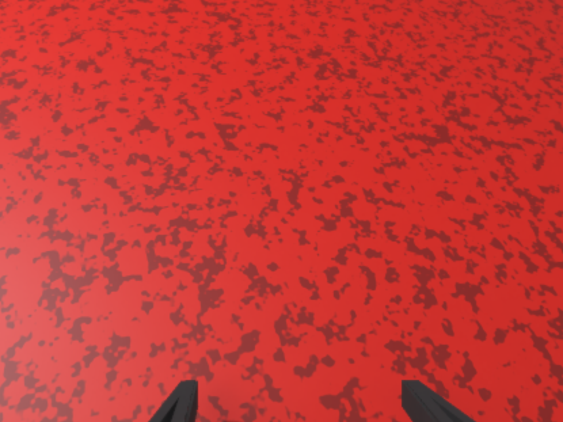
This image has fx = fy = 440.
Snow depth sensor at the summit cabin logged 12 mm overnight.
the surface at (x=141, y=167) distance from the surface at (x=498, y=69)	248 mm
